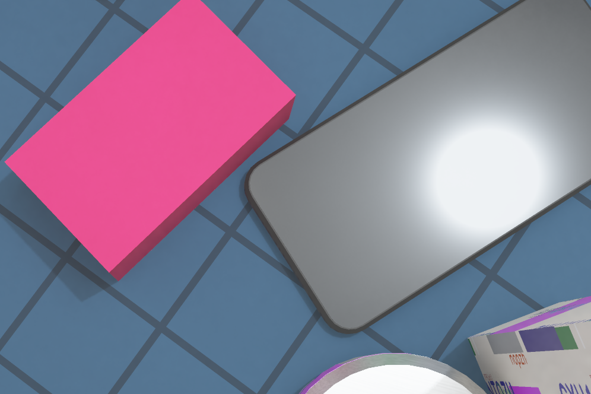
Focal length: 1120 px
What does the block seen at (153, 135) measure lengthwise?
About 9.1 cm.
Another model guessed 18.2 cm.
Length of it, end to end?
About 9.1 cm.
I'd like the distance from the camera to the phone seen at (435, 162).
About 42.9 cm.
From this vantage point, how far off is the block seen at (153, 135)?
About 40 cm.
